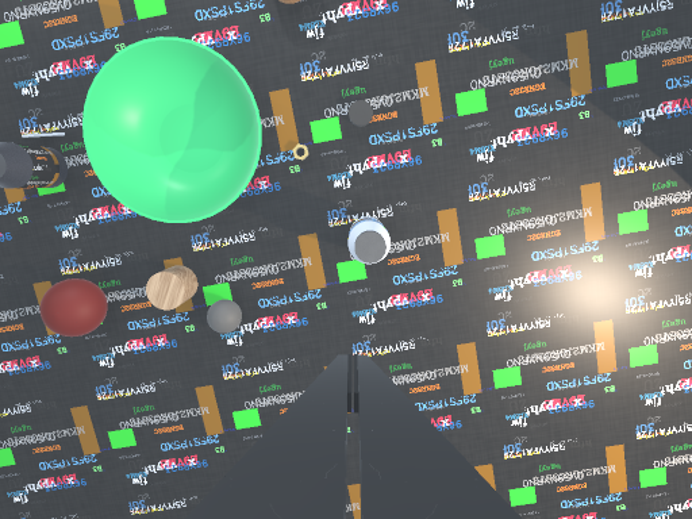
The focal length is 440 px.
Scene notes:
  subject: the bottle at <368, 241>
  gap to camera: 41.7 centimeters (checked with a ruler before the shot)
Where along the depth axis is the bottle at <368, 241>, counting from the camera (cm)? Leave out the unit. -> 41.7
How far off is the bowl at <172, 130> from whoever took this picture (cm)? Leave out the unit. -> 50.6
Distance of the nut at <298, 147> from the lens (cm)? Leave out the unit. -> 50.2
